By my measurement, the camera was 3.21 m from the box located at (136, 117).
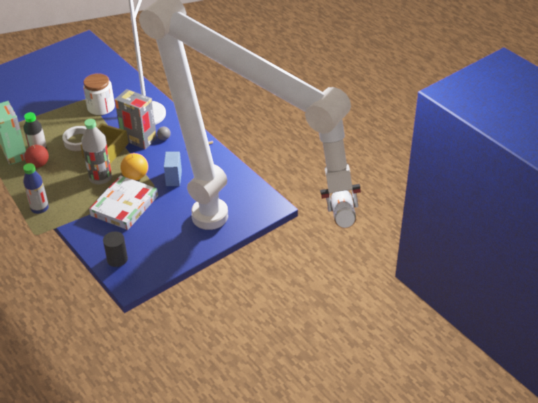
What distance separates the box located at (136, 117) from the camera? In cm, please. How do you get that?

Depth = 321.0 cm (as stated)
No estimate is needed, so the answer is 321.0 cm.
